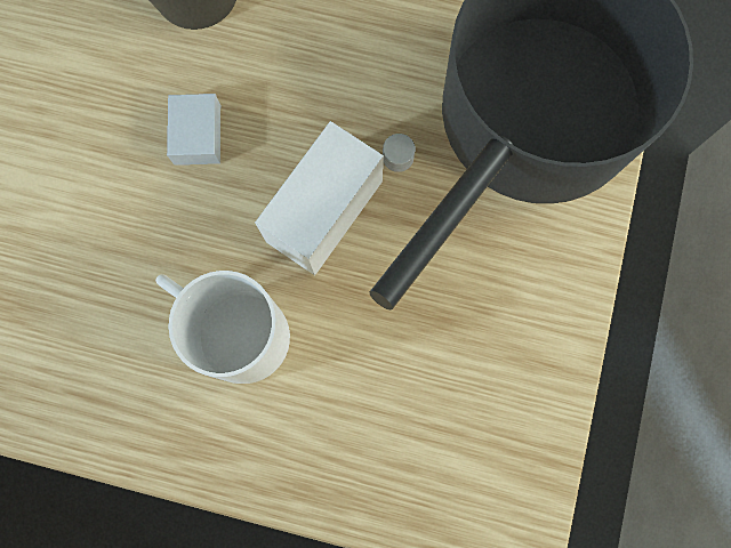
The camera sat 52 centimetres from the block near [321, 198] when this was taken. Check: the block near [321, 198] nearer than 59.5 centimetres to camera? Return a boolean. true
